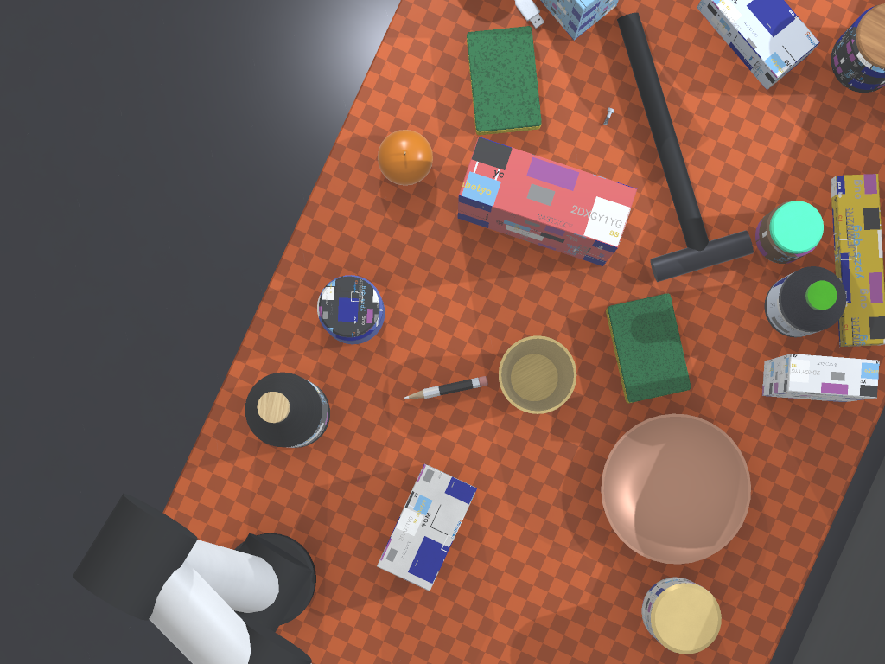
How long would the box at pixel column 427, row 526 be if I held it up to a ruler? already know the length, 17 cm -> 17 cm.
